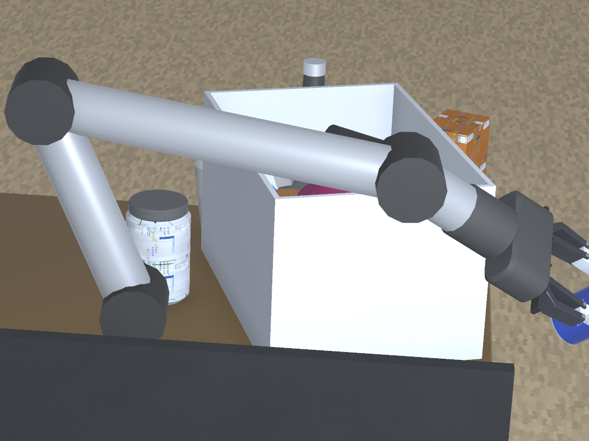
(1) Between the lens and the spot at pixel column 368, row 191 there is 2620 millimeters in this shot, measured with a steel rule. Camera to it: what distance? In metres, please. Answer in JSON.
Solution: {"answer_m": 2.62}
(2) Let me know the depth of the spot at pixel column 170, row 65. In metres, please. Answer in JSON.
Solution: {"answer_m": 7.64}
